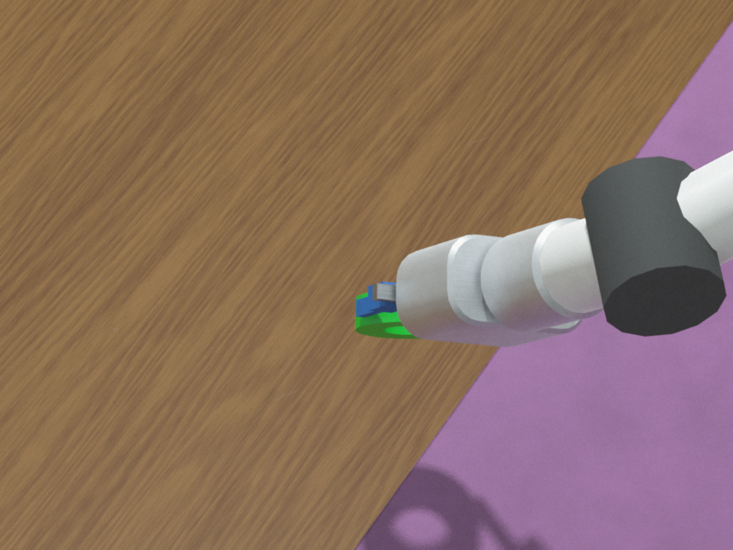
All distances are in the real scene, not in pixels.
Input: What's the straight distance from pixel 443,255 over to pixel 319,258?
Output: 1.29 meters
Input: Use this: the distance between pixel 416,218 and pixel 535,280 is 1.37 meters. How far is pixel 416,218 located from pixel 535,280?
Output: 1.37 meters
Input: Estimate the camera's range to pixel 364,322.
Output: 1.69 meters
